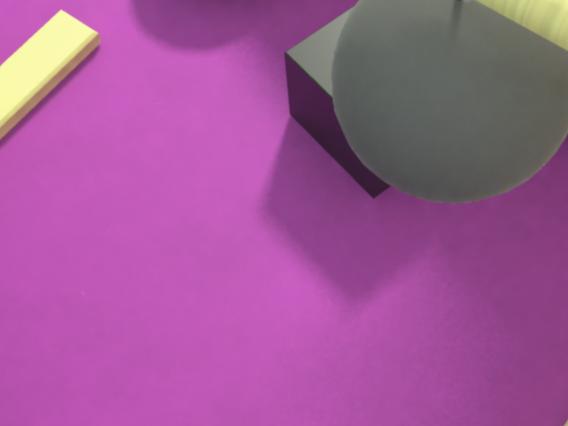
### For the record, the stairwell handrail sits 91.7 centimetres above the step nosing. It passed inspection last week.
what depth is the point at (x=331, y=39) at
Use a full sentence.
The z-distance from the camera to the point at (x=331, y=39) is 57.3 centimetres.

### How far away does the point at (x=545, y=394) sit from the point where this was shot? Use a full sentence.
Along the camera's viewing axis, the point at (x=545, y=394) is 53.1 centimetres out.

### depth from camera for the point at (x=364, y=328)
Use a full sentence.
The distance from the camera to the point at (x=364, y=328) is 55.4 centimetres.

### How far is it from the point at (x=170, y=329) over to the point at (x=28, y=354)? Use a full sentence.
From the point at (x=170, y=329) to the point at (x=28, y=354) it is 7.3 centimetres.

